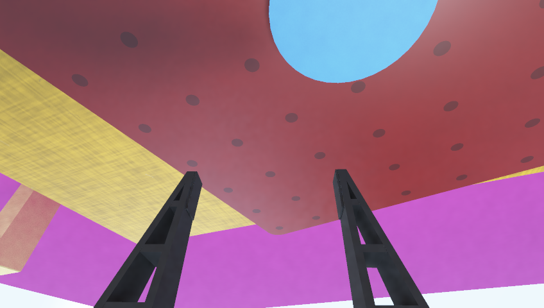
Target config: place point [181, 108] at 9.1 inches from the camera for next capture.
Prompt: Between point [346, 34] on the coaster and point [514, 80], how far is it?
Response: Taking depth into account, point [346, 34] on the coaster and point [514, 80] are 5.6 inches apart.

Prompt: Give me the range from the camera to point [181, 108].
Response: The distance between the lens and point [181, 108] is 8.8 inches.

